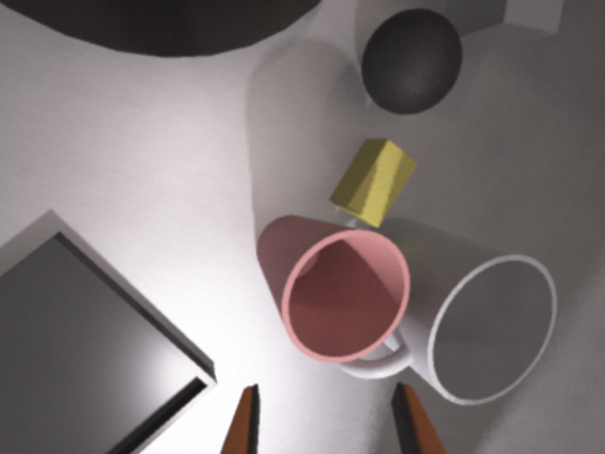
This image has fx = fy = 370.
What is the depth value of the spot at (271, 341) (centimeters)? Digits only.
26.7

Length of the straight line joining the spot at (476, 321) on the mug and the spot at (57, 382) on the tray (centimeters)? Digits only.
27.3

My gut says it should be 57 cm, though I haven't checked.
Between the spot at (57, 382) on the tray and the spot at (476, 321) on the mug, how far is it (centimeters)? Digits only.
27.3

